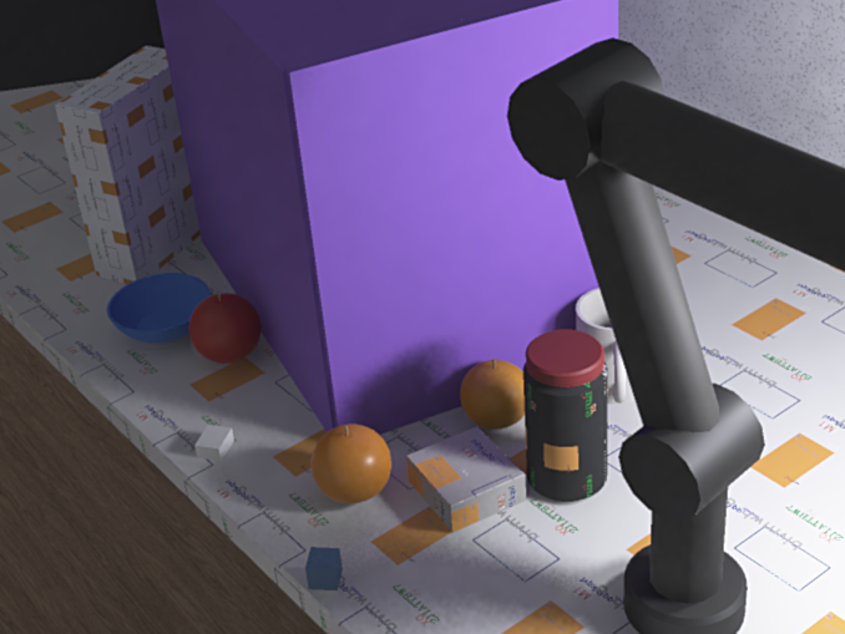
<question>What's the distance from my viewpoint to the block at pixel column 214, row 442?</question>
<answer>Approximately 1281 mm.</answer>
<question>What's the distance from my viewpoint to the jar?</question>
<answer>Approximately 1130 mm.</answer>
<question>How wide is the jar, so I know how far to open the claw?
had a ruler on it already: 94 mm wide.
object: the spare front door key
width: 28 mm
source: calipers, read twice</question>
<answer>94 mm.</answer>
